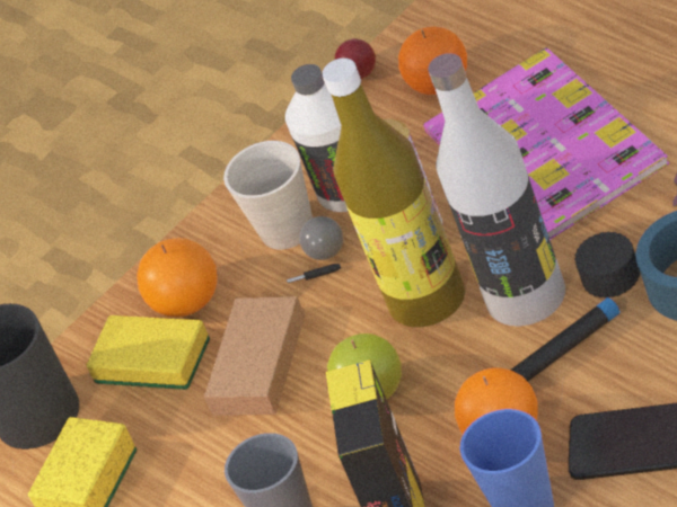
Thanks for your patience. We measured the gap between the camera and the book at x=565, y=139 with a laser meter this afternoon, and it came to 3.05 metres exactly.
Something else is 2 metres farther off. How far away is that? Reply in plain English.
That would be 5.05 metres.
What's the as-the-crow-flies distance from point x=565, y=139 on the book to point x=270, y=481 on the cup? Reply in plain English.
0.5 metres
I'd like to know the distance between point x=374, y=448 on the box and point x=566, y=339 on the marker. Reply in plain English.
I get 0.31 metres.
